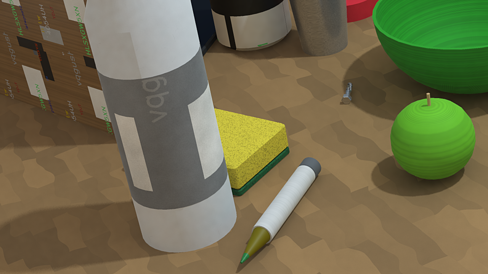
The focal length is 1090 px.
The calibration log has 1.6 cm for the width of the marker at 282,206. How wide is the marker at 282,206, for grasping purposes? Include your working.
Real size = 1.6 cm (your figure)
Answer: 1.6 cm
